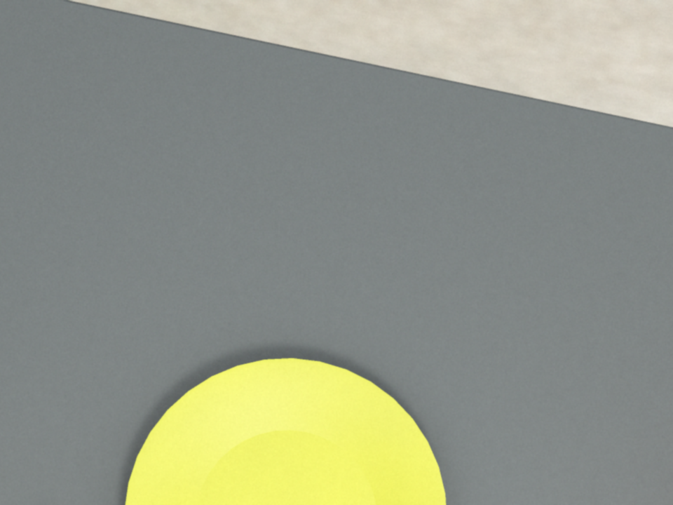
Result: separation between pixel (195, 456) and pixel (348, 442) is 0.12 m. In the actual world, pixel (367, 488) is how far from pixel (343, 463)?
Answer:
Straight line: 0.03 m.
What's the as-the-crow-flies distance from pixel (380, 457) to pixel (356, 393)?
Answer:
0.05 m
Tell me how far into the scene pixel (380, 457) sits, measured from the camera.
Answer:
It's 2.16 m away.
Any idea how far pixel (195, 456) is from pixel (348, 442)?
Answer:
0.12 m
